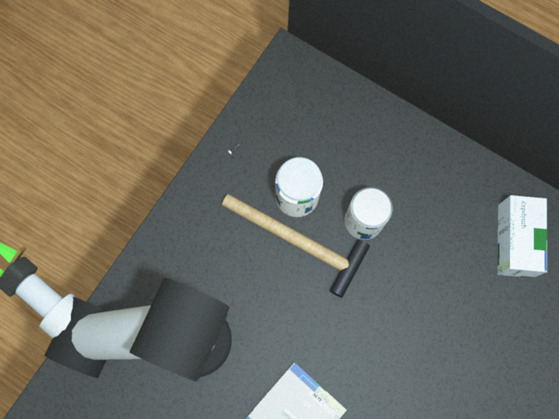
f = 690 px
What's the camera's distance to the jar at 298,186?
120 cm.

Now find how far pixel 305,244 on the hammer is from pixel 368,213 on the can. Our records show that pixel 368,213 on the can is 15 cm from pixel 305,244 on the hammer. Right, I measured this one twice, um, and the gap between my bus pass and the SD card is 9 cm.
15 cm.

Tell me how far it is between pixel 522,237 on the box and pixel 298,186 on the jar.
44 cm.

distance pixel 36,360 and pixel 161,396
98 cm.

